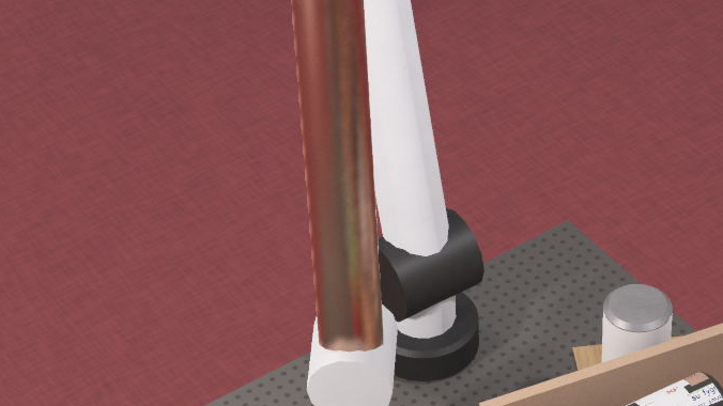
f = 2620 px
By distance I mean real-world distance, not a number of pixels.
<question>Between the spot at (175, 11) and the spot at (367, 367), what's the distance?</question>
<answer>about 209 centimeters</answer>
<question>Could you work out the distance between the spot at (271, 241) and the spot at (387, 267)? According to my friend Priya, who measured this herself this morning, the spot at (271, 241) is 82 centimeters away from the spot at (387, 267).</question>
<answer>82 centimeters</answer>
